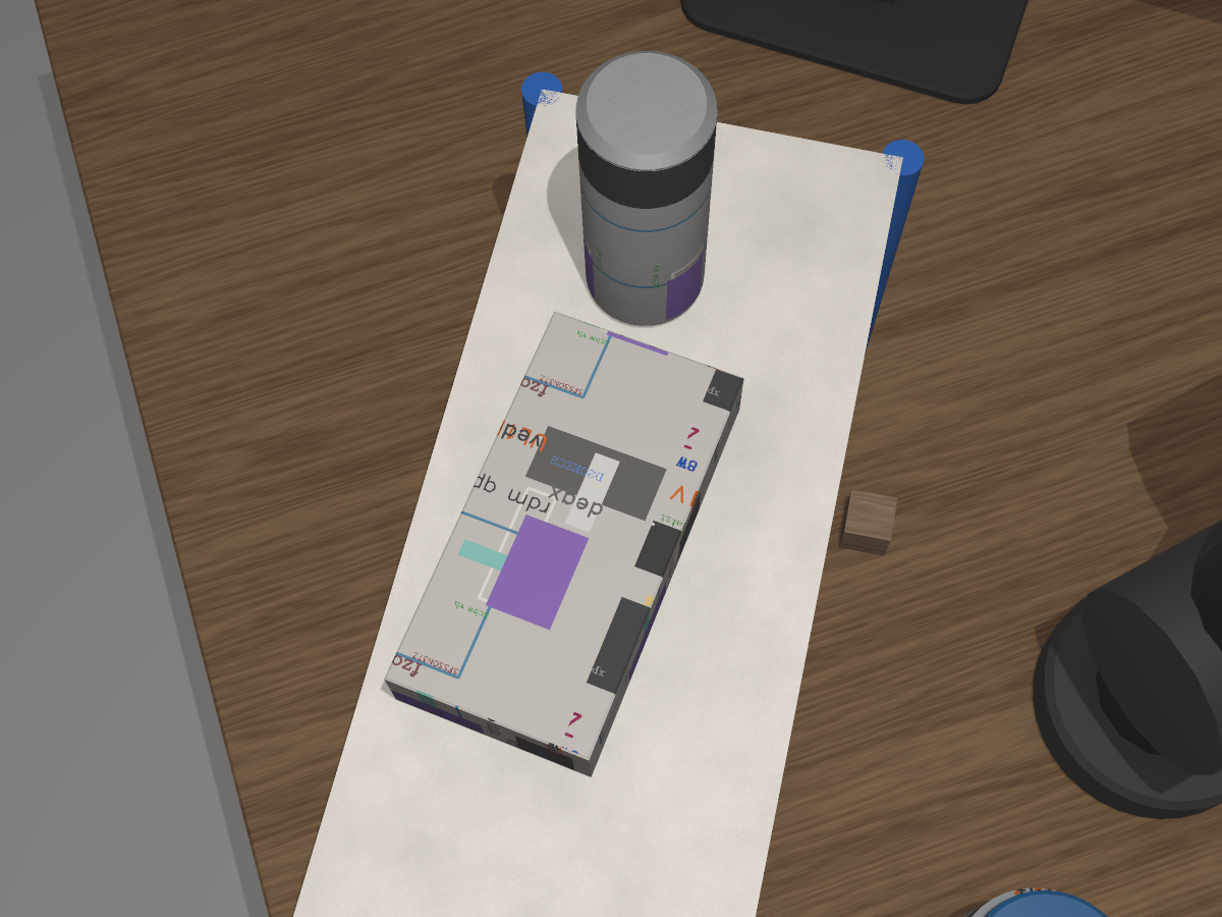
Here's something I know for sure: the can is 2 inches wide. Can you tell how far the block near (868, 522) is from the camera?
Approx. 35 inches
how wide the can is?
2 inches
